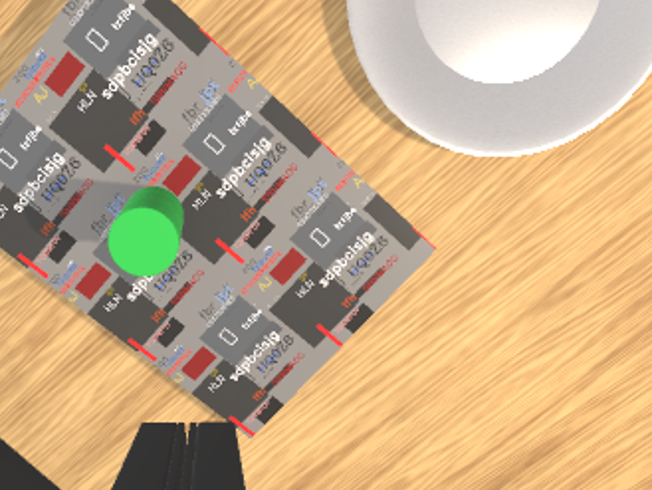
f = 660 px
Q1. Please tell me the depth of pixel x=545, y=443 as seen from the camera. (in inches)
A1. 18.4

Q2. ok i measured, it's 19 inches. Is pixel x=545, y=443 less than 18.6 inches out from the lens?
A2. No

